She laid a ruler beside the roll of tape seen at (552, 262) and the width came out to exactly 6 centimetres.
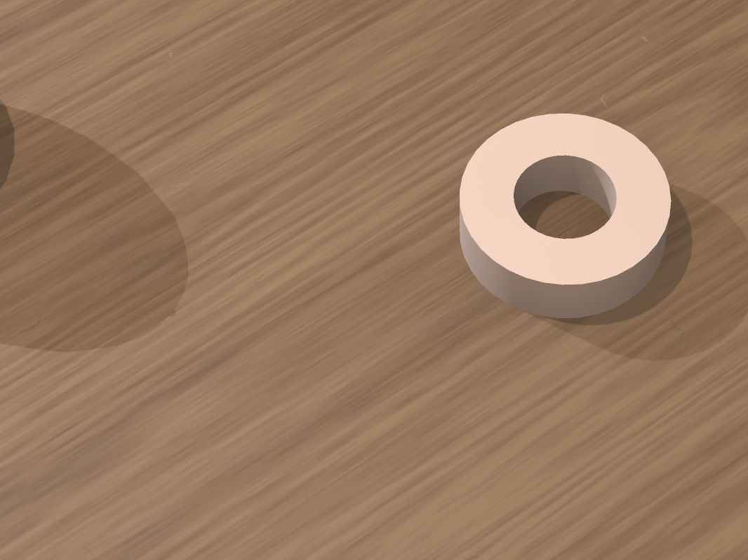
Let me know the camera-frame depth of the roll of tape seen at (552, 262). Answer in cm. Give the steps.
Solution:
Physical size = 6.0 cm (from the question)
Opposite edges: (459, 215), (669, 215)
Apparent size = 669 - 459 = 210 px
Focal length ≈ 1930 px
Depth = focal length · physical size / apparent size = 1930 · 6.0 / 210 = 55.1 cm
